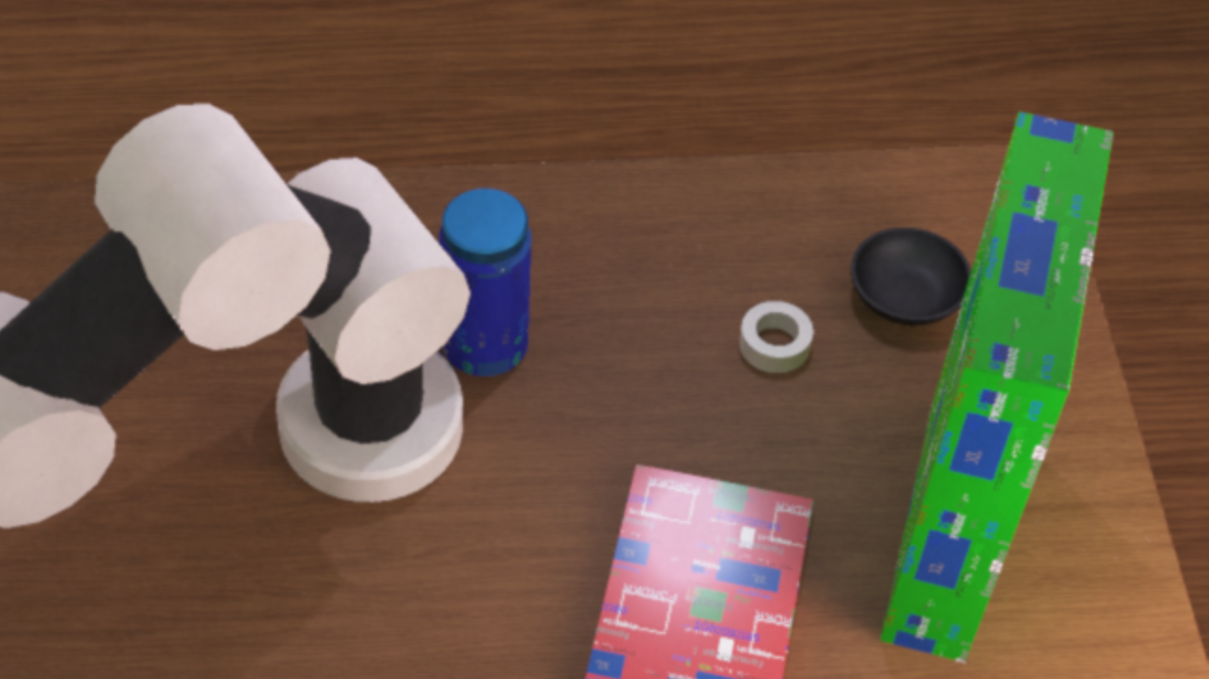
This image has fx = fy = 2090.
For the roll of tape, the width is 5cm.
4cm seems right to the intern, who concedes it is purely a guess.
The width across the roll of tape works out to 5cm.
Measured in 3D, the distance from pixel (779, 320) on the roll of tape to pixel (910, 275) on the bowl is 11cm.
